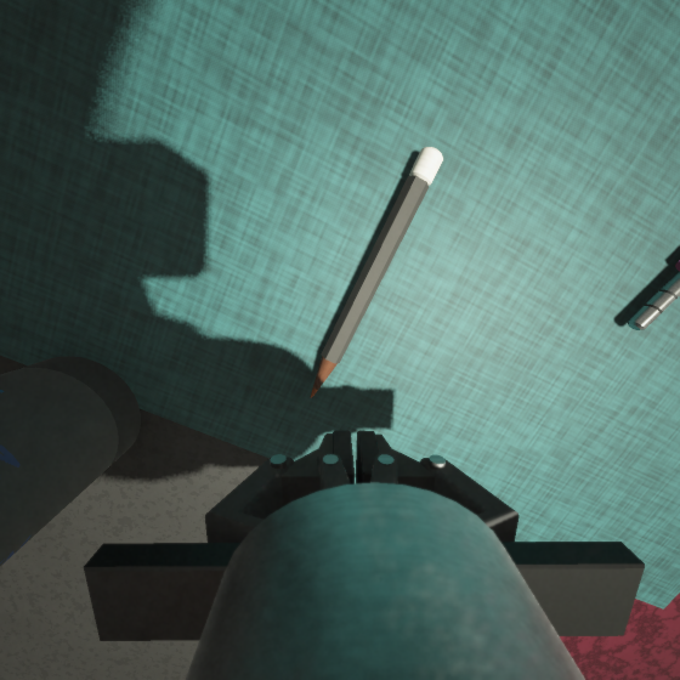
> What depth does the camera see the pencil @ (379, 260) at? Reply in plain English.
11.3 cm from the camera.
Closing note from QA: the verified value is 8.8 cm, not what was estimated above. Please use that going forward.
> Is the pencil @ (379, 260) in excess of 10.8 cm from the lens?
No
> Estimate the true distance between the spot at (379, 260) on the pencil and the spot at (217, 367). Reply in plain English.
I get 6.4 cm.
